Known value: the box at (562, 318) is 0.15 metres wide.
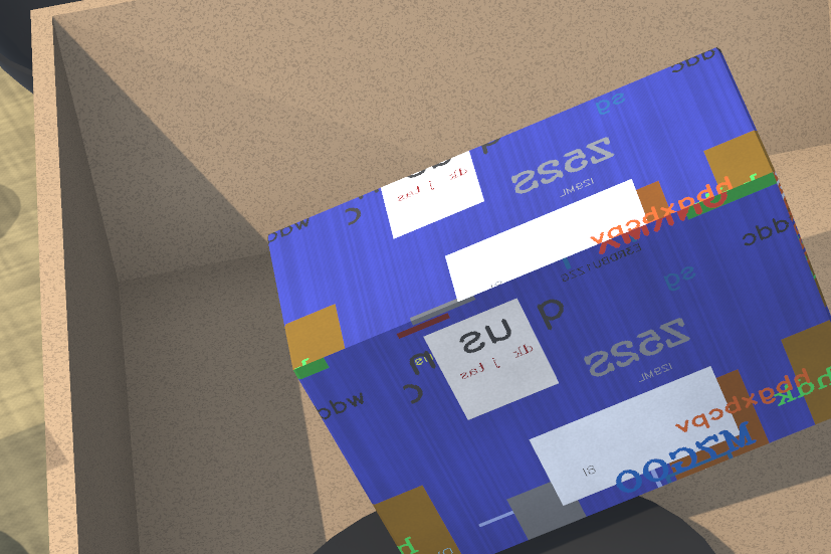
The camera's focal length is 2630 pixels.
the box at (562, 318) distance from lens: 0.769 metres
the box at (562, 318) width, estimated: 0.15 metres
